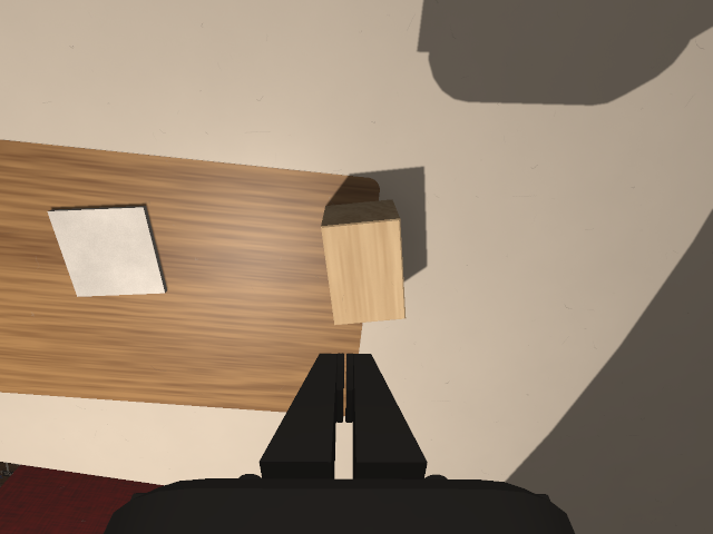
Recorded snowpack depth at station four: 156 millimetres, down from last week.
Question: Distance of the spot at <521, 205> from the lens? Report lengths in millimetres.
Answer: 270 millimetres

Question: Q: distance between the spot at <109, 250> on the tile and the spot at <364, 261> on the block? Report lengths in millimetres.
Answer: 178 millimetres

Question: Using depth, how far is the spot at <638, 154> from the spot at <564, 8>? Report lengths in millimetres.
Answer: 103 millimetres

